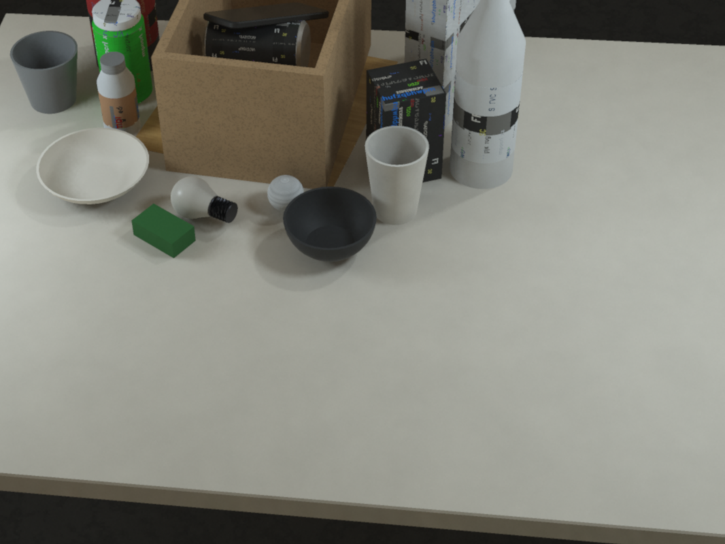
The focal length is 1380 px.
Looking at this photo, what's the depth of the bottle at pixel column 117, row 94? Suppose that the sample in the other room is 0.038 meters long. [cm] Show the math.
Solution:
Physical size ≈ 10.2 cm
Edge pixels: (111, 51), (123, 131)
Size in the image = √((123 − 111)² + (131 − 51)²) = 81 px
Distance from the camera = focal length × physical size / size in the image = 1380 × 10.2 / 81 = 173.8 cm
